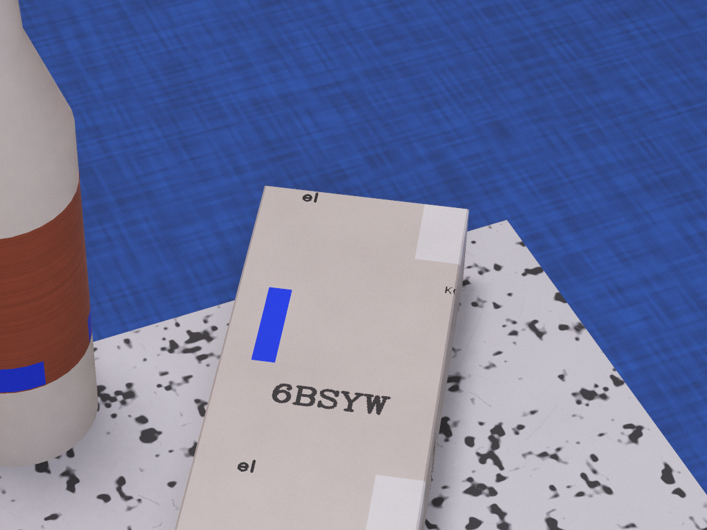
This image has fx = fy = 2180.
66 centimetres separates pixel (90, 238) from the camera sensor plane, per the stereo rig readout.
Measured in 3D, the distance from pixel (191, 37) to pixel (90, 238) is 10 centimetres.
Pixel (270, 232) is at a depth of 62 centimetres.
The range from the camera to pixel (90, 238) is 66 centimetres.
